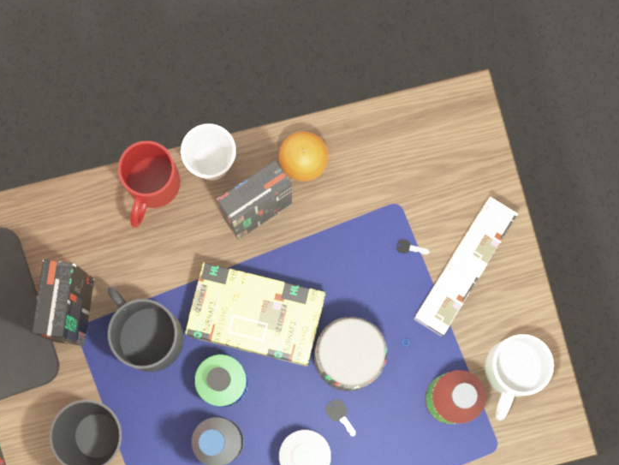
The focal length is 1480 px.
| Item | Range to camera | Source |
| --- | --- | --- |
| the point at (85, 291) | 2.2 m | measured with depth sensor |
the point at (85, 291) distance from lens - 2.2 m
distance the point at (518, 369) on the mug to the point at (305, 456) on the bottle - 0.39 m
